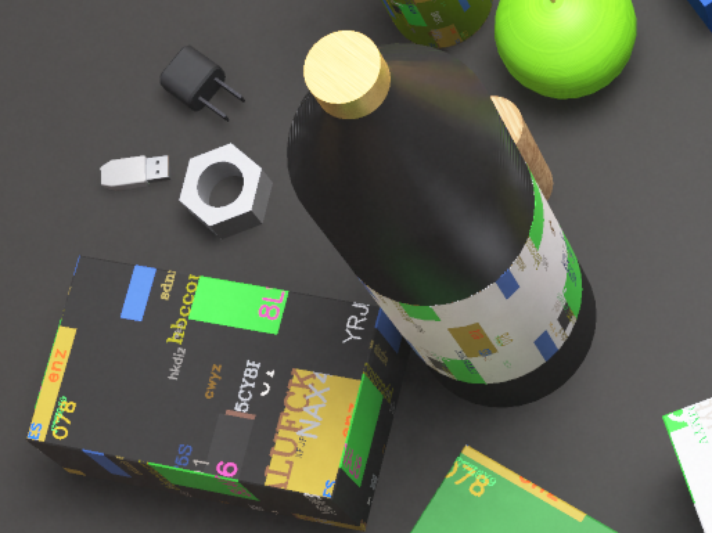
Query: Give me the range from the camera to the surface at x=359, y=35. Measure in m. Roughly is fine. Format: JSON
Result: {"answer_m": 1.03}
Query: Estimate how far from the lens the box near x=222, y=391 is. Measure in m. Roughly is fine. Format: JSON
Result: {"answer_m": 1.27}
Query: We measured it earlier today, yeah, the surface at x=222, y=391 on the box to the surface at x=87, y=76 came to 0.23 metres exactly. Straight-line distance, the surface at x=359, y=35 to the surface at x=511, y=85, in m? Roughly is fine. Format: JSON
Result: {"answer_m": 0.33}
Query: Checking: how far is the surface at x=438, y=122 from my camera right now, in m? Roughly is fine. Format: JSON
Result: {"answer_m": 1.08}
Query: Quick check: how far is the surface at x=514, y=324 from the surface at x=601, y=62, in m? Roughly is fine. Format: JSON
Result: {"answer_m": 0.16}
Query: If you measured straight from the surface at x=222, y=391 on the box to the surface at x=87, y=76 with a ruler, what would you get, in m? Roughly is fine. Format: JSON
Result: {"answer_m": 0.23}
